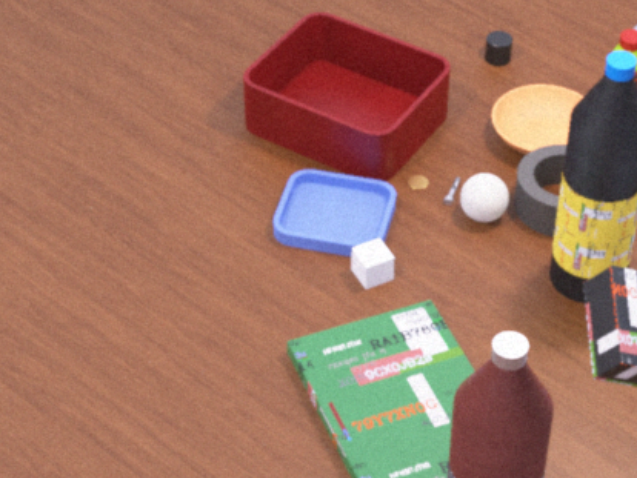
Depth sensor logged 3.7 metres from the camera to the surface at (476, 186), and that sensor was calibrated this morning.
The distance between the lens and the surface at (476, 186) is 3.7 metres.
